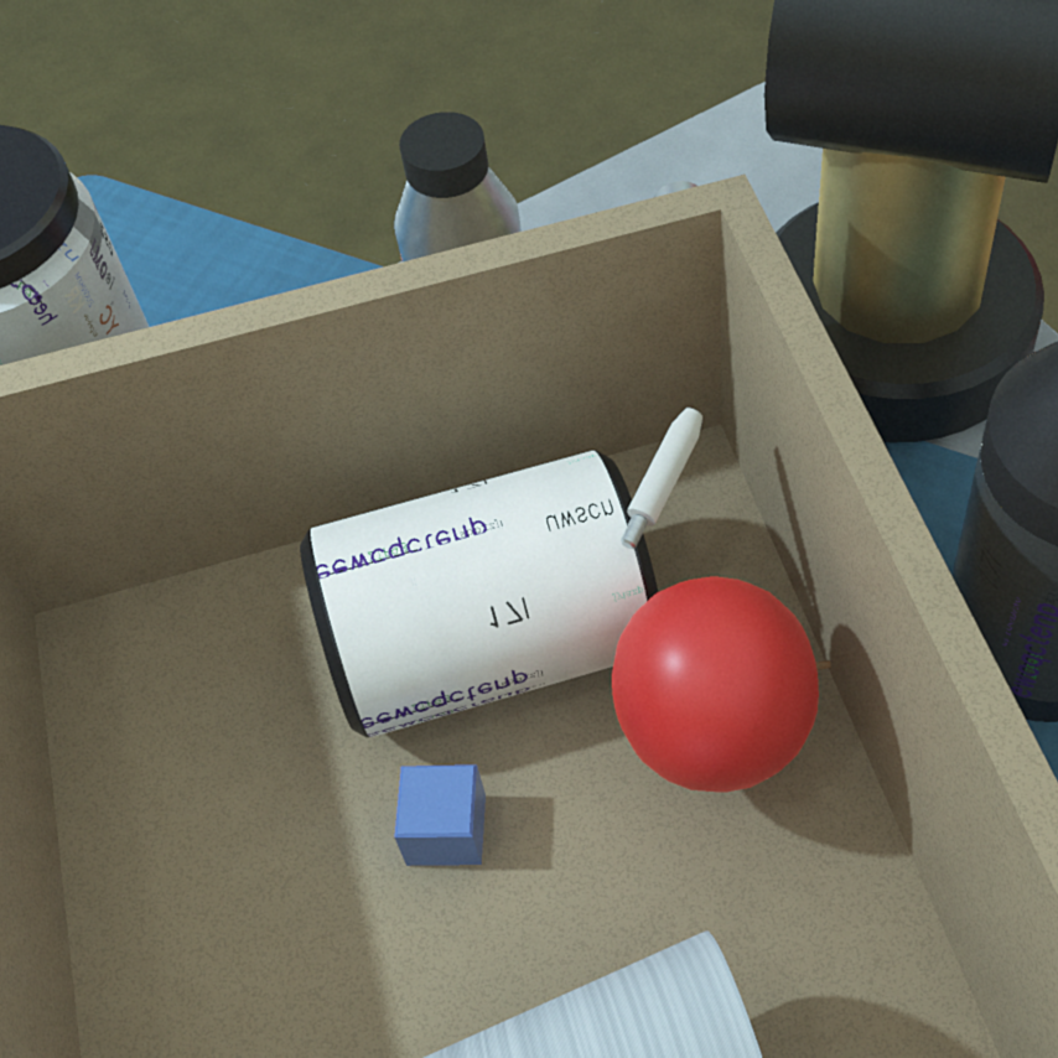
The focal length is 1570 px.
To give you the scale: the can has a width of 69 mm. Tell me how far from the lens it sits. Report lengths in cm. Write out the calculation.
Actual size ≈ 6.9 cm (given)
Endpoints: (454, 490), (512, 695)
Size in the image = √((512 - 454)² + (695 - 490)²) = 213 px
Depth = focal length · actual size / size in the image = 1570 · 6.9 / 213 = 50.9 cm
